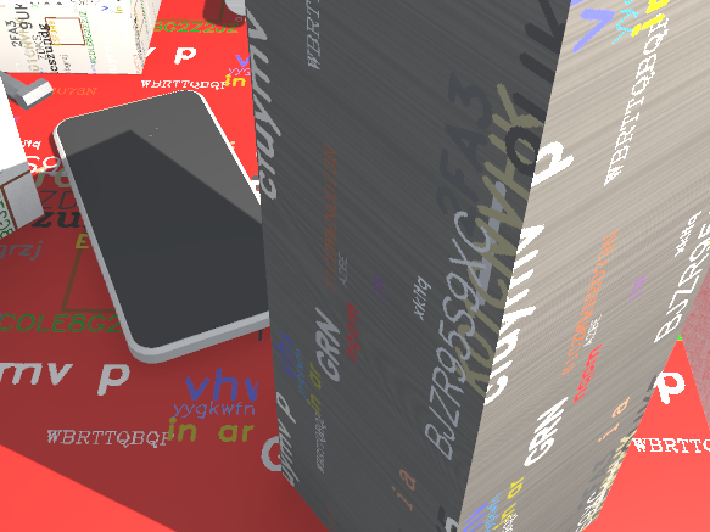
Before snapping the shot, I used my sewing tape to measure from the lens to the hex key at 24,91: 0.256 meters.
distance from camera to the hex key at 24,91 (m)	0.256
